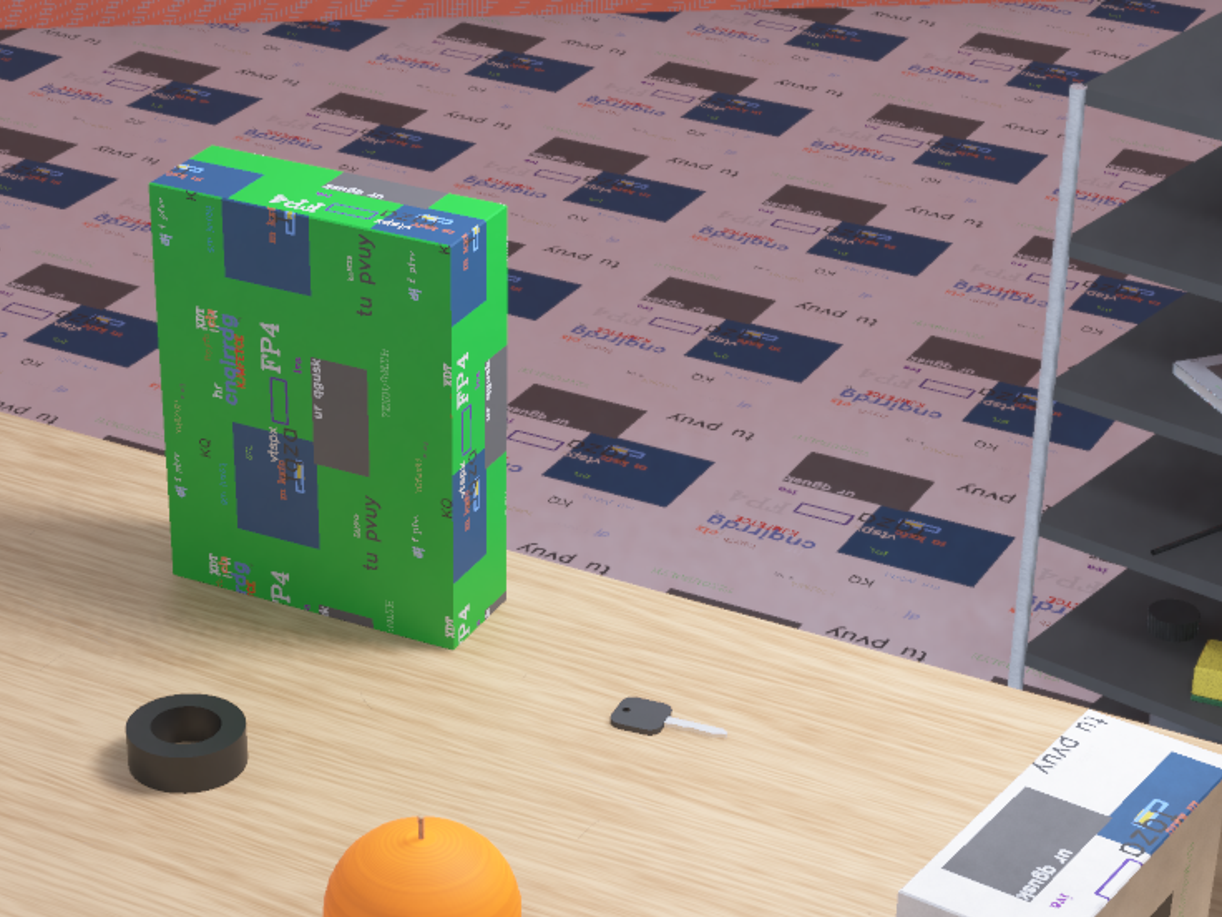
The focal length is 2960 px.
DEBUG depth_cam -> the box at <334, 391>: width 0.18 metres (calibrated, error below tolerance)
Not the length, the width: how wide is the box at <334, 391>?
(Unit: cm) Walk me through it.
Real span = 18.0 cm (as stated)
So the width is 18.0 cm.
